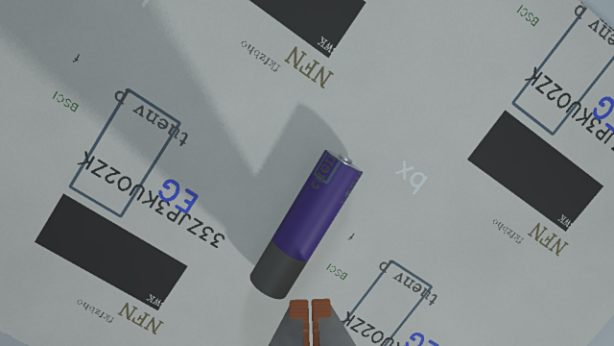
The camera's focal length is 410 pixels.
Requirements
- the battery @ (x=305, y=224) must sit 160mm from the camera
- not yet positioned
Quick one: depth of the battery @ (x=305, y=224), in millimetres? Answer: 127mm
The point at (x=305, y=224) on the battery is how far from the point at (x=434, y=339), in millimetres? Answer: 73mm
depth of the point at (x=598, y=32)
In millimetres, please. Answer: 134mm
